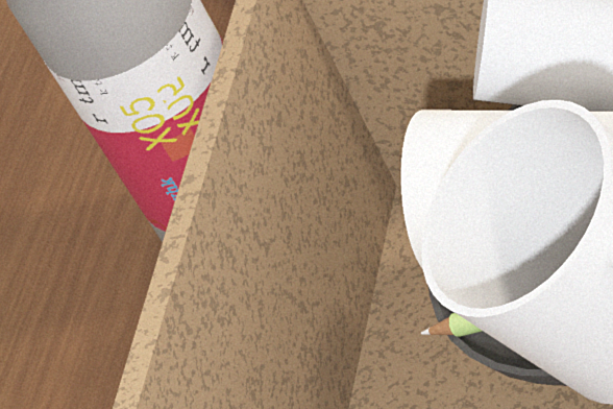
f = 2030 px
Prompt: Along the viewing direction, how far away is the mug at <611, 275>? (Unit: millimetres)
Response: 683

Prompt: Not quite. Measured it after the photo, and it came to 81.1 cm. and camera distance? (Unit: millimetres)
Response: 811

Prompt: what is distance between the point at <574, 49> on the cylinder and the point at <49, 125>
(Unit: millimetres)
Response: 494

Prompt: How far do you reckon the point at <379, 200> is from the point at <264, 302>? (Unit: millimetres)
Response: 178

